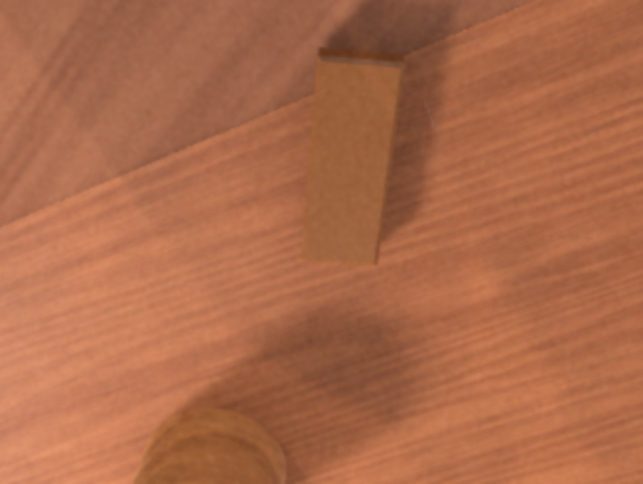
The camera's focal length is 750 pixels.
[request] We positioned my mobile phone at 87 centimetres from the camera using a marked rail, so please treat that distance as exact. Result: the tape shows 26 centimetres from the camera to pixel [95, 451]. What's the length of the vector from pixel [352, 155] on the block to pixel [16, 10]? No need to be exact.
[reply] 10 centimetres
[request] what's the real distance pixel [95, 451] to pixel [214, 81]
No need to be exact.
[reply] 14 centimetres
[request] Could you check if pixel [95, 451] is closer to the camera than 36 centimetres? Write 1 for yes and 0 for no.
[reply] 1
